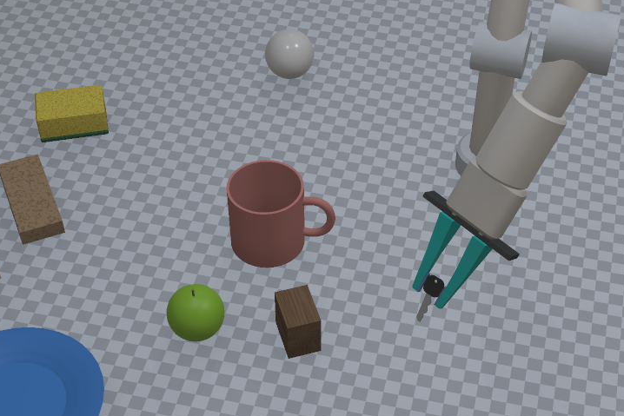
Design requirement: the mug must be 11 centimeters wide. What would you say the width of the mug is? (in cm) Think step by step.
Depth ≈ 130.6 cm
Edges: (230, 177), (302, 249)
Size in pixels = √((302 - 230)² + (249 - 177)²) = 102 px
Focal length ≈ 1130 px
Real size = depth · size in pixels / focal length = 130.6 · 102 / 1130 = 11.8 cm
